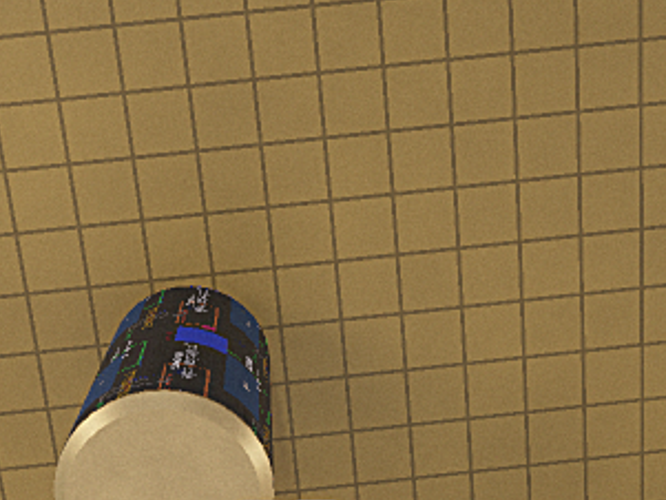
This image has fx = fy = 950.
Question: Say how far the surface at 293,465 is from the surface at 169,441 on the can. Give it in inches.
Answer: ~5.7 inches.

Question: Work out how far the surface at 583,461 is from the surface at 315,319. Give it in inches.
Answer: ~5.4 inches.

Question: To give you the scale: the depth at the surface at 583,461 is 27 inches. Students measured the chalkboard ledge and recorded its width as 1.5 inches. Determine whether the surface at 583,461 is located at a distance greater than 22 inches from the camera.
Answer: Yes.

